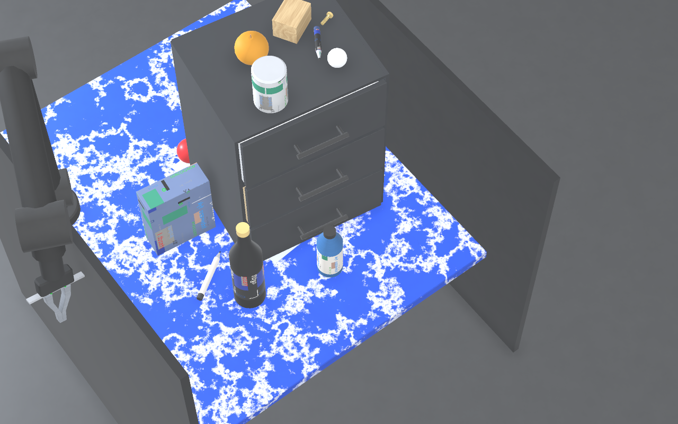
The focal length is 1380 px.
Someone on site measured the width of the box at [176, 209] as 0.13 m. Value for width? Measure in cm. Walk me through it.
Physical size ≈ 13.0 cm (your figure)
So the width is 13.0 cm.
